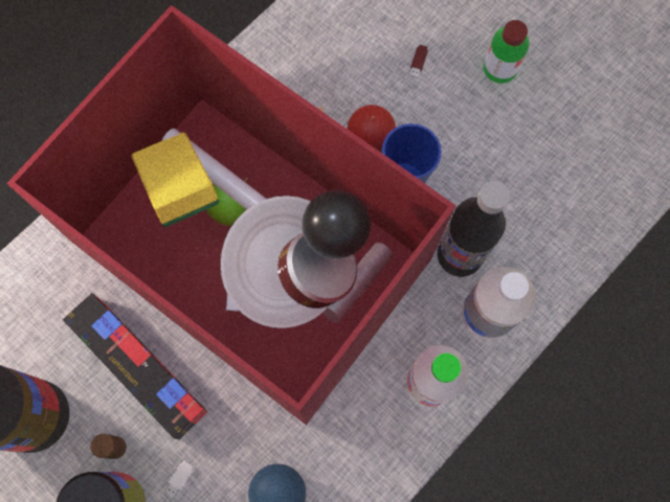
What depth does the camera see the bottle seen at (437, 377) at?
870 mm
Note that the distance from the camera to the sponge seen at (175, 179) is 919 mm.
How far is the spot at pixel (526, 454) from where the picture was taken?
1664 mm
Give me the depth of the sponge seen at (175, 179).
919 mm
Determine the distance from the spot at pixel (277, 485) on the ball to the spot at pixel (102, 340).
273 mm
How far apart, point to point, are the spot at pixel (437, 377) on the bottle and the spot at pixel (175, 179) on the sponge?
358 mm
